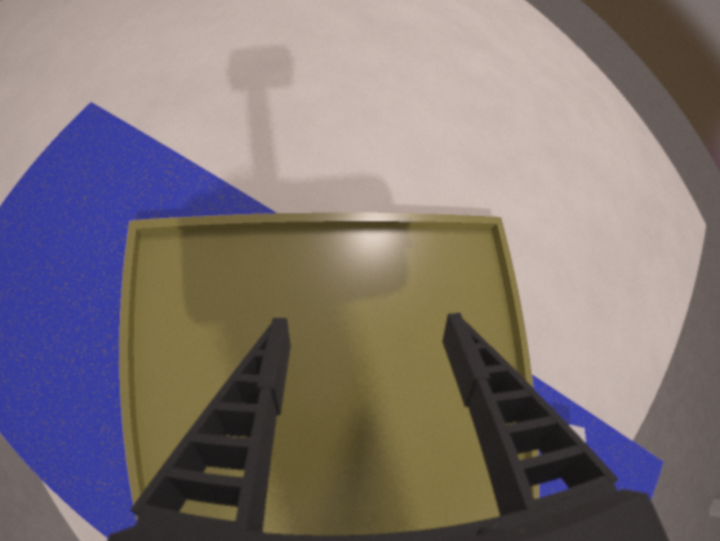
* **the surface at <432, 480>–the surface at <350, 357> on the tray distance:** 0.092 m.
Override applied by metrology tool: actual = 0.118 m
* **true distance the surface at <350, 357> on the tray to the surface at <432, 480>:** 0.118 m.
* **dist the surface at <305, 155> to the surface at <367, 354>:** 0.176 m.
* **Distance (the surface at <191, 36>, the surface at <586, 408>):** 0.603 m.
